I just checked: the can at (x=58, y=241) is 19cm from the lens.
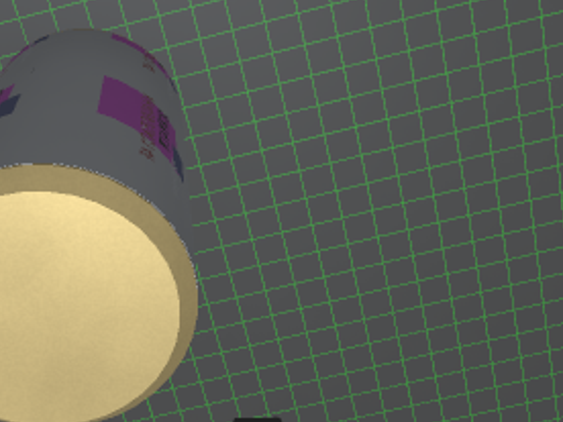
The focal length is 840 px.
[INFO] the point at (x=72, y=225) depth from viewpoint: 19cm
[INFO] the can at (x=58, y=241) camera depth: 19cm
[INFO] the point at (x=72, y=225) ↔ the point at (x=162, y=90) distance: 10cm
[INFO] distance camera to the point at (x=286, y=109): 33cm
